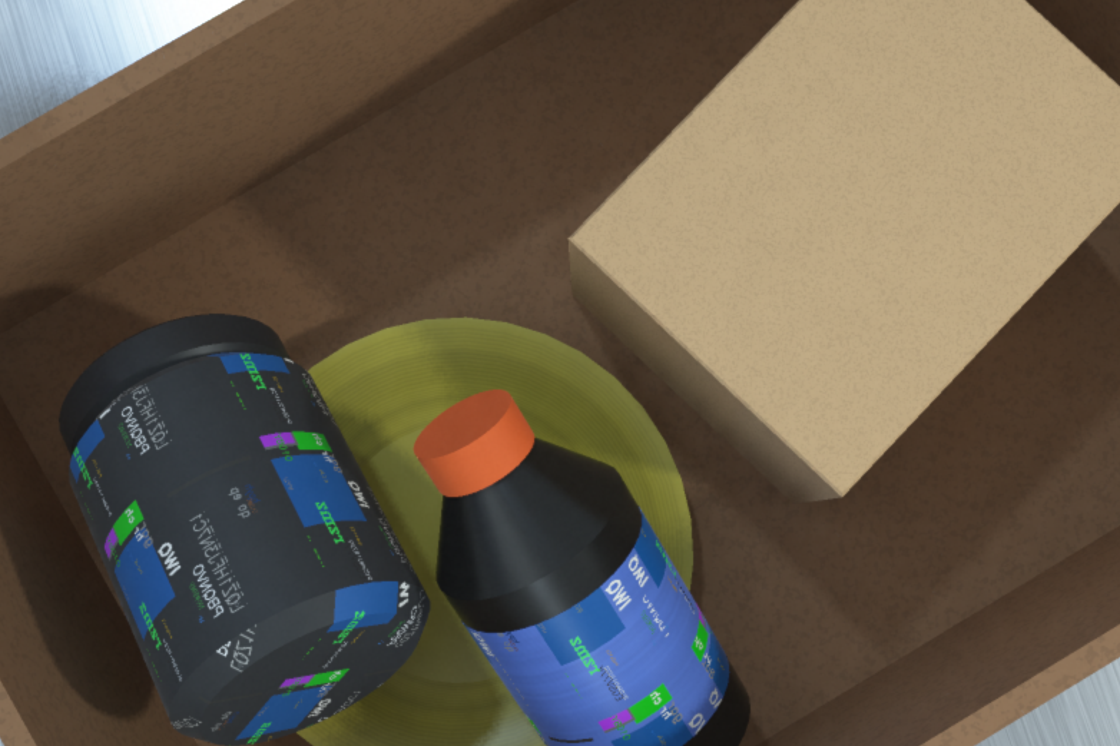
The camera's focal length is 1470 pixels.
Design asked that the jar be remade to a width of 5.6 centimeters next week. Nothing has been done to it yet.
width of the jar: 7.3 centimeters
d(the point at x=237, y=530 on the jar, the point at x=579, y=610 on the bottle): 9.2 centimeters
